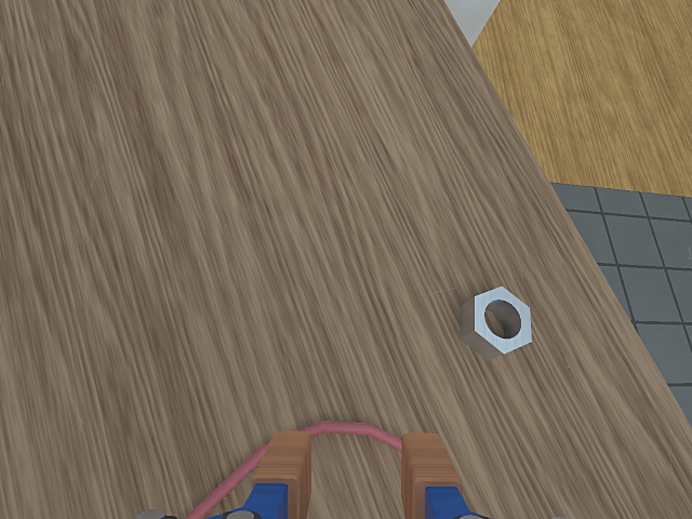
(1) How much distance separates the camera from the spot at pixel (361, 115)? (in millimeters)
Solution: 249 mm.
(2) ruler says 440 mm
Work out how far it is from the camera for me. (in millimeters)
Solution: 440 mm.
